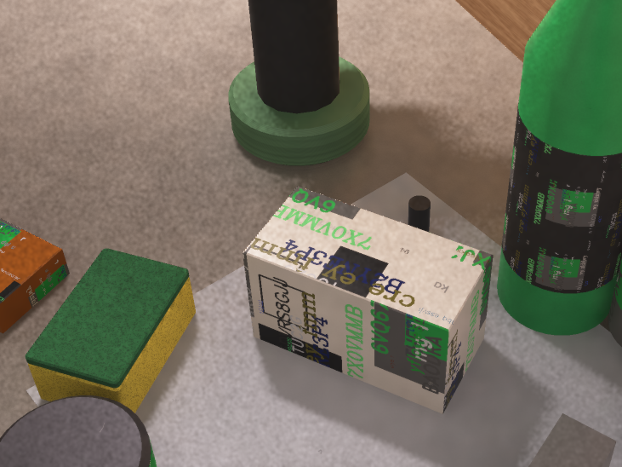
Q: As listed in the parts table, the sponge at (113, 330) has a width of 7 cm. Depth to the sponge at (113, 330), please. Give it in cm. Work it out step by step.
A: Physical size ≈ 7.0 cm (as stated)
Edge pixels: (63, 303), (163, 363)
Size in pixels = sqrt((163 - 63)^2 + (363 - 303)^2) = 117 px
Focal length ≈ 1030 px
Distance from the camera = focal length * physical size / size in pixels = 1030 * 7.0 / 117 = 61.6 cm
